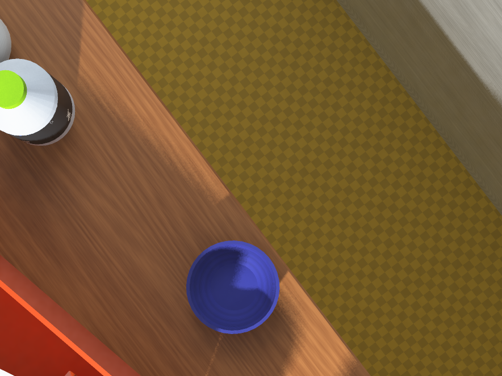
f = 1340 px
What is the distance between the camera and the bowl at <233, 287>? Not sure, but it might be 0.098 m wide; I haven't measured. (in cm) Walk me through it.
Actual size ≈ 8.2 cm
Opposite edges: (186, 287), (279, 287)
Apparent size = 279 − 186 = 93 px
Depth = focal length × actual size / apparent size = 1340 × 8.2 / 93 = 118.2 cm
